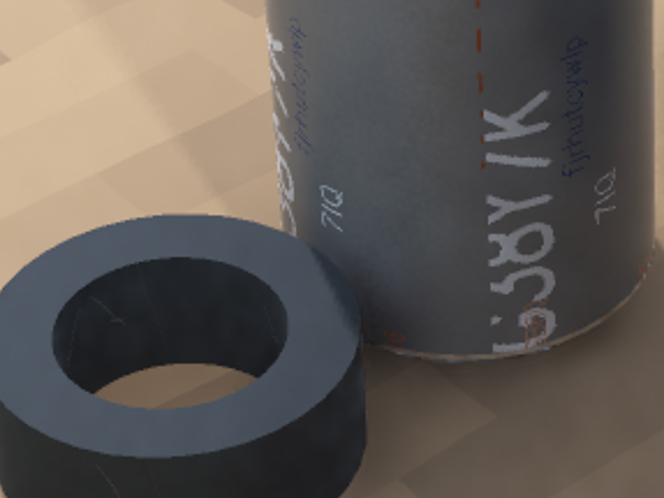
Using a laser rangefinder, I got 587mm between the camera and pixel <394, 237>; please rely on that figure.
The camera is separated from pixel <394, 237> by 587mm.
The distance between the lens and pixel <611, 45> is 576mm.
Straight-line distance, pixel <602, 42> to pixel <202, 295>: 68mm.
